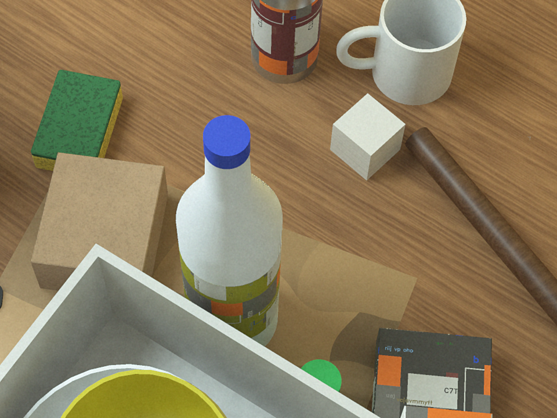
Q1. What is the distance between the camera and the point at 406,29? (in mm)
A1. 1194

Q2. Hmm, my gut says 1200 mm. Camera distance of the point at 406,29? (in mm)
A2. 1194

